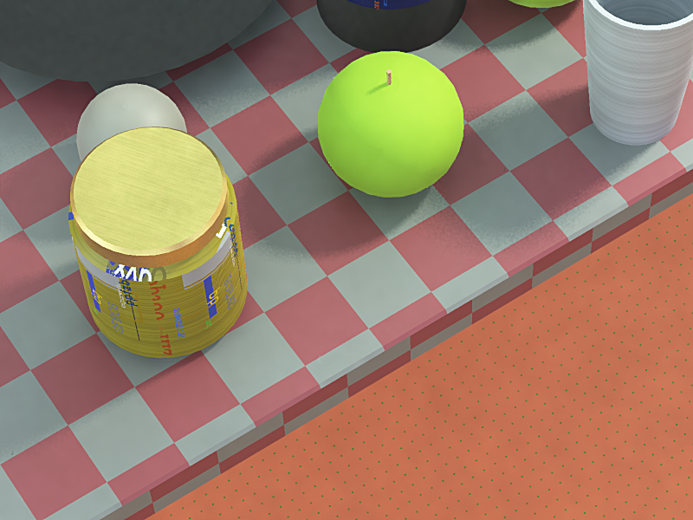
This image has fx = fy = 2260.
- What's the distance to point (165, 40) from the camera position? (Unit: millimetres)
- 1291 mm
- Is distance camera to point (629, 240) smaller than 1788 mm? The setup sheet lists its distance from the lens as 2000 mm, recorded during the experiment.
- Nope
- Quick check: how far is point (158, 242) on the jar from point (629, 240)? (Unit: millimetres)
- 962 mm
